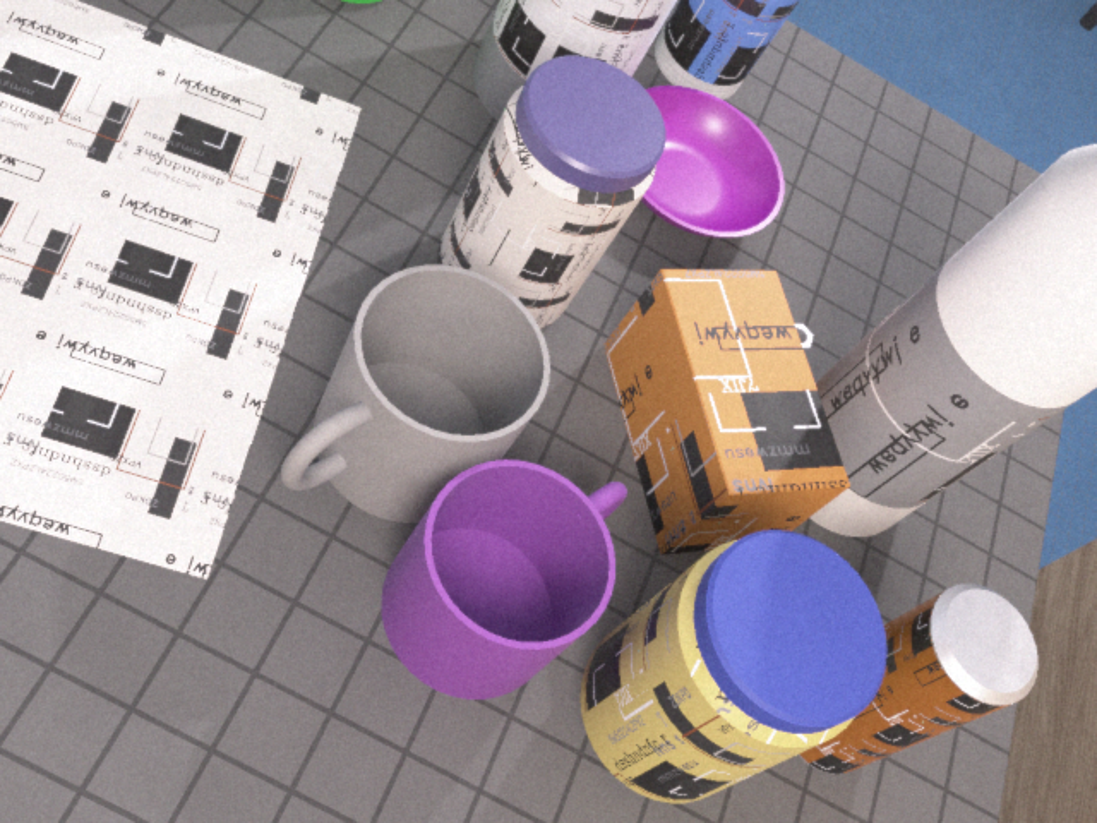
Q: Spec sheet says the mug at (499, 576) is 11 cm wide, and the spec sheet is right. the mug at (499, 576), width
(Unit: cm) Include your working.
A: Real size = 11.0 cm, as given
There's nothing to calculate: the width is 11.0 cm.
